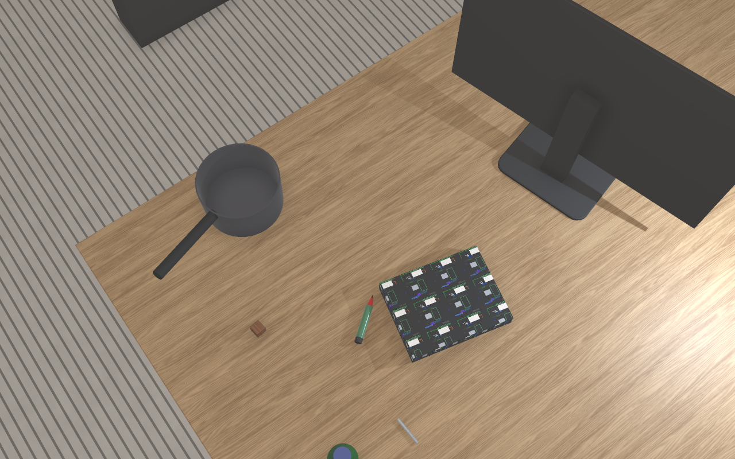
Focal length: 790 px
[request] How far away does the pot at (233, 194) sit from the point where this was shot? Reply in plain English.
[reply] The camera is 1.66 m from the pot at (233, 194).
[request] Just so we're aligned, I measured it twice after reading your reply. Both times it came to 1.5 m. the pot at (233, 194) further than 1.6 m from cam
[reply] No.
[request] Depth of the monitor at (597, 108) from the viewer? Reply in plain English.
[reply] The camera is 1.29 m from the monitor at (597, 108).
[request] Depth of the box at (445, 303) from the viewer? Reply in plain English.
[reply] The depth is 1.38 m.
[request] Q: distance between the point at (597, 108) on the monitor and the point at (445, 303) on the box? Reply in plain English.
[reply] I get 0.42 m.
